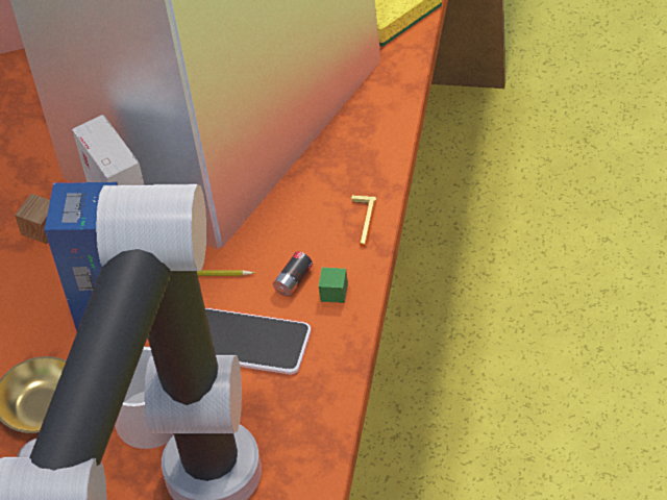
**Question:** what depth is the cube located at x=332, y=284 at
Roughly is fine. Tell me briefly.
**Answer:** Looks like 2.2 m.

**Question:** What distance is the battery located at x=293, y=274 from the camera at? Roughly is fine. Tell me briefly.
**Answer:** About 2.3 m from the camera.

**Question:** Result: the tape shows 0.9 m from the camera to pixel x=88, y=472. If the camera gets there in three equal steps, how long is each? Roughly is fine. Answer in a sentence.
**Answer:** It works out to 0.3 m.

